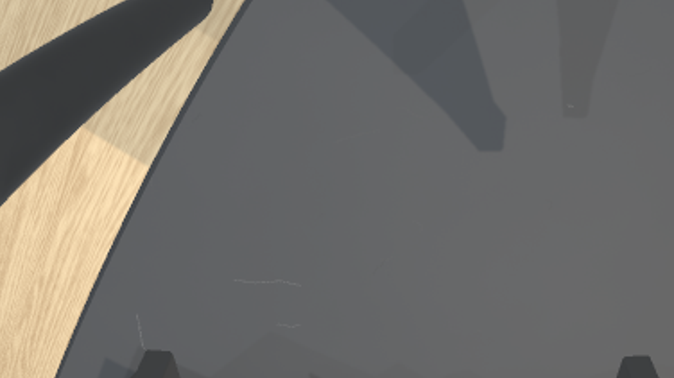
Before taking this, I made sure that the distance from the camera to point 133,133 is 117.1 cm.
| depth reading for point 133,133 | 117.1 cm |
